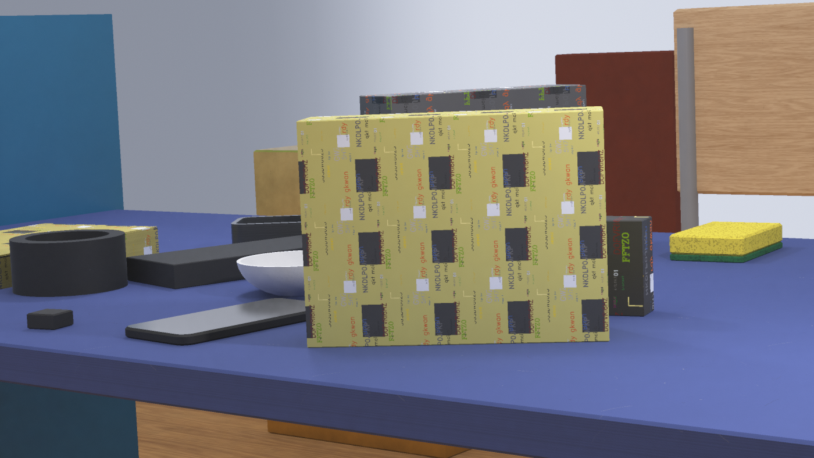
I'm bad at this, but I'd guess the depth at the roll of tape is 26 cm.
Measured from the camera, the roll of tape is 146.2 cm away.
